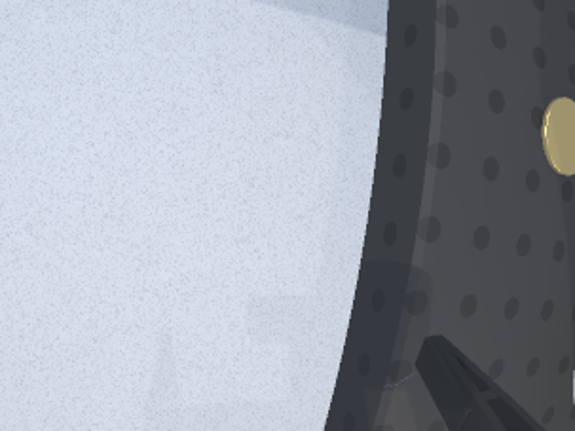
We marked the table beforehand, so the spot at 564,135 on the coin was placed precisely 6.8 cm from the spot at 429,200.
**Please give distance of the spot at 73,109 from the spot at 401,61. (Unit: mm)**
approximately 927 mm

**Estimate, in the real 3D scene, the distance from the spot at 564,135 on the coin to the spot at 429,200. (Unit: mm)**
68 mm

